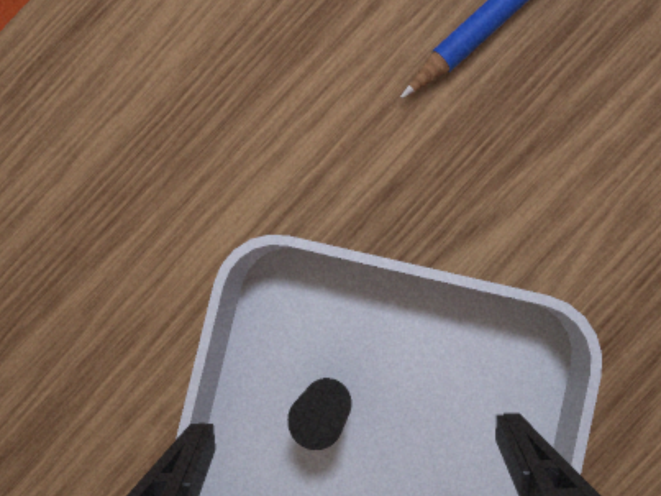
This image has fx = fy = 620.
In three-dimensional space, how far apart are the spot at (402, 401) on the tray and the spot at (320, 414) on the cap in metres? 0.04m.
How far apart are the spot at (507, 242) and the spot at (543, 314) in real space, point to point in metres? 0.03m.
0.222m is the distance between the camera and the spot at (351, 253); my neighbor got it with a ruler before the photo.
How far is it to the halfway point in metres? 0.111m.
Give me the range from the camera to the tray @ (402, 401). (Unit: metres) 0.242m.
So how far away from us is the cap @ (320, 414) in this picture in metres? 0.215m.
